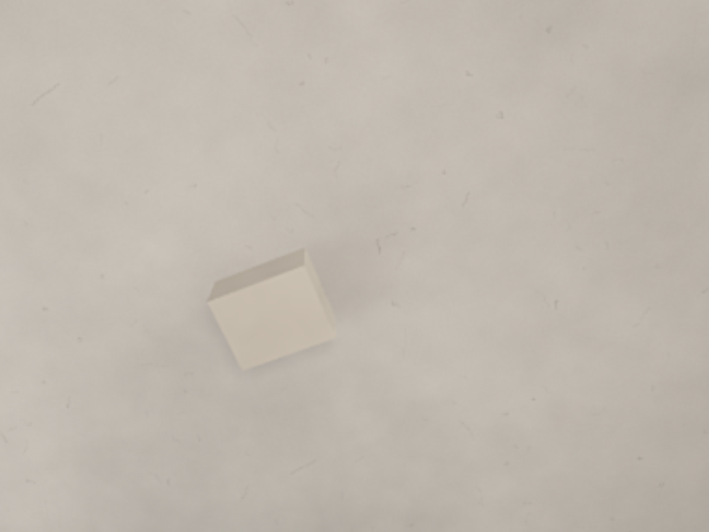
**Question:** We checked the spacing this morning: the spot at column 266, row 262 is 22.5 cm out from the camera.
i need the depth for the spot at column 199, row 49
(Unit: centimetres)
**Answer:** 19.7

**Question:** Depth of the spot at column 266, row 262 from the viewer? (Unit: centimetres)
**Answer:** 22.5

